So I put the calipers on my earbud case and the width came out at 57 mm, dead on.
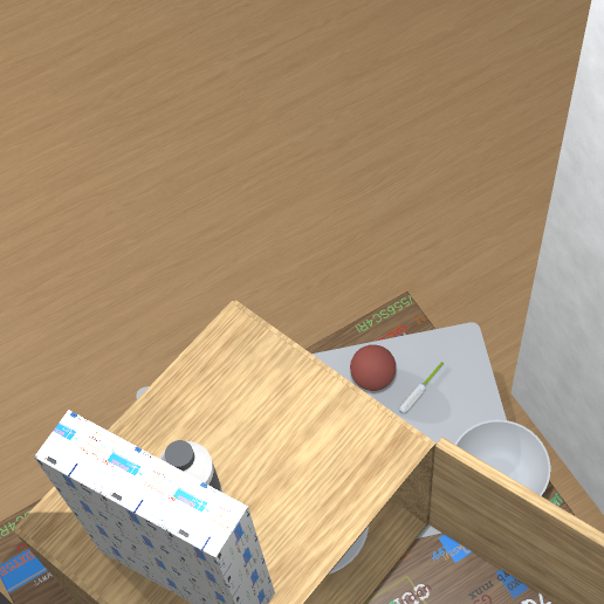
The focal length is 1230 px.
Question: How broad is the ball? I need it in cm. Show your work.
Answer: Depth ~ 174.0 cm
Opposite edges: (350, 367), (396, 367)
Size in pixels = 396 - 350 = 46 px
Real size = depth * size in pixels / focal length = 174.0 * 46 / 1230 = 6.5 cm
